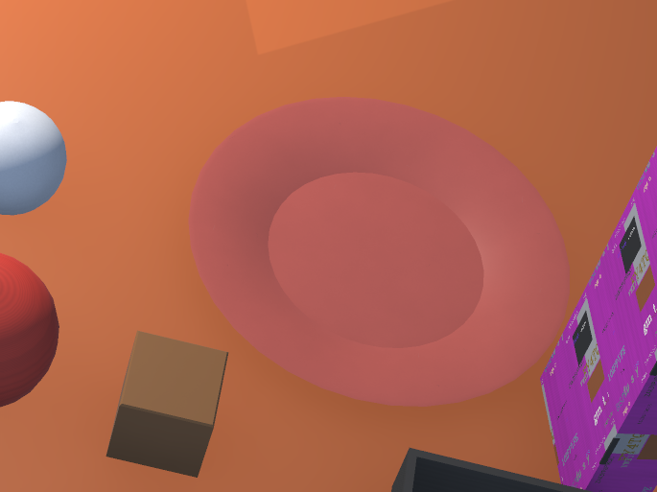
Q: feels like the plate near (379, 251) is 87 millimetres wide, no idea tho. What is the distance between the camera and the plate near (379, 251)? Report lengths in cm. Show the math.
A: Real size ≈ 20.0 cm
Edges: (194, 190), (564, 313)
Size in pixels = √((564 - 194)² + (313 - 190)²) = 390 px
Focal length ≈ 2260 px
Distance from the camera = focal length × real size / size in pixels = 2260 × 20.0 / 390 = 115.9 cm
